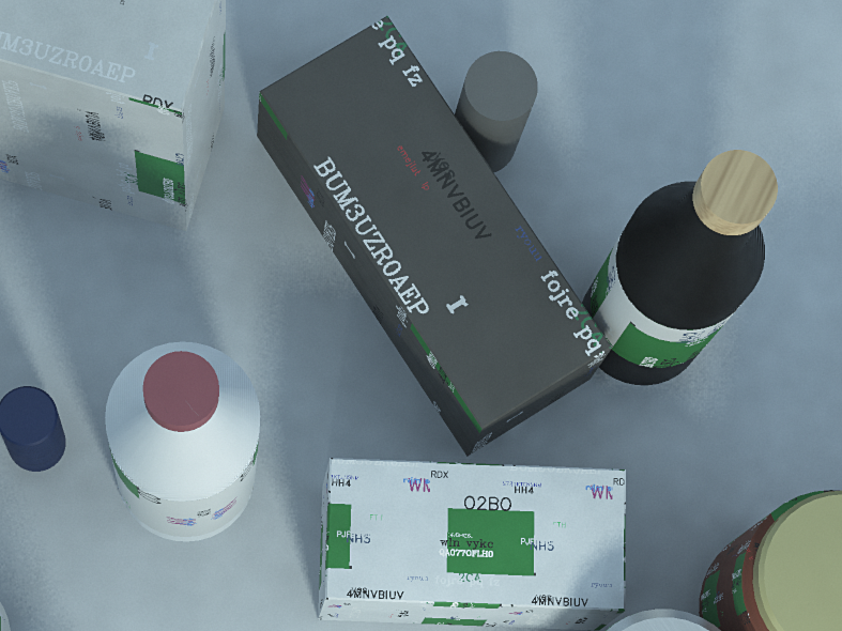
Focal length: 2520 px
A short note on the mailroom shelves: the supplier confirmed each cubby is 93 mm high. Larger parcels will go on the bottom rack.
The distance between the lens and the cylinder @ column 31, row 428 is 1111 mm.
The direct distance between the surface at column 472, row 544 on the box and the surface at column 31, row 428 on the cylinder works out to 200 mm.
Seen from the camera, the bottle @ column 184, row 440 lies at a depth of 1010 mm.
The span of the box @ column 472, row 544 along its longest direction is 132 mm.
